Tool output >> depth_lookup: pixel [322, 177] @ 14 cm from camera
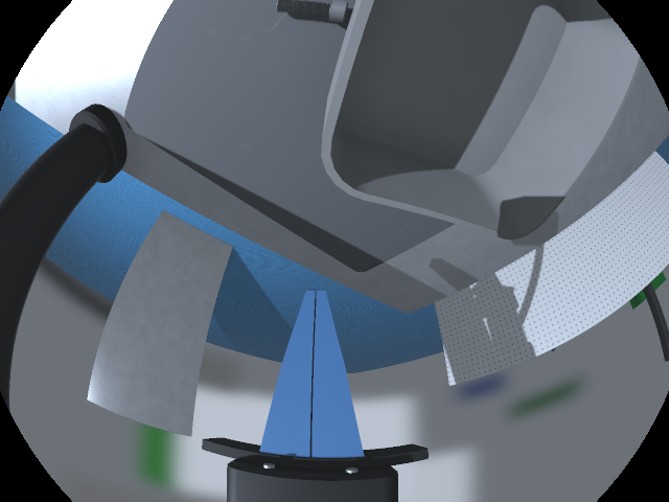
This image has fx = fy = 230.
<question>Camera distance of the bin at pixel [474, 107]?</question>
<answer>9.3 cm</answer>
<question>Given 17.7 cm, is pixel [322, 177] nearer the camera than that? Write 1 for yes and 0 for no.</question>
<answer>1</answer>
